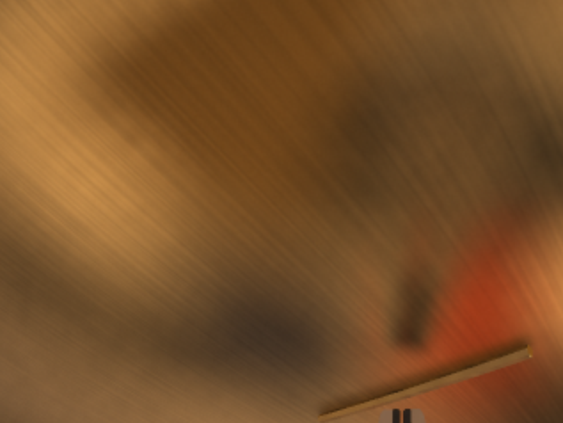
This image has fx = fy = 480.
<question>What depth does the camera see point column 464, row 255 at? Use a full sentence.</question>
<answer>Measured from the camera, point column 464, row 255 is 0.081 m away.</answer>
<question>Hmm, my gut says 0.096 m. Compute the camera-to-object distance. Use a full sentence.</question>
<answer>Seen from the camera, point column 464, row 255 lies at a depth of 0.081 m.</answer>
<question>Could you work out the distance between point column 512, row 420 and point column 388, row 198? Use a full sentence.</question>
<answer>In the real scene, point column 512, row 420 and point column 388, row 198 are separated by 0.096 m, point to point.</answer>
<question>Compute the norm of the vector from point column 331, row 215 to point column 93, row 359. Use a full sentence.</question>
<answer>Taking depth into account, point column 331, row 215 and point column 93, row 359 are 0.122 m apart.</answer>
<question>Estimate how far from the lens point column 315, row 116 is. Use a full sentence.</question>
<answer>Seen from the camera, point column 315, row 116 lies at a depth of 0.07 m.</answer>
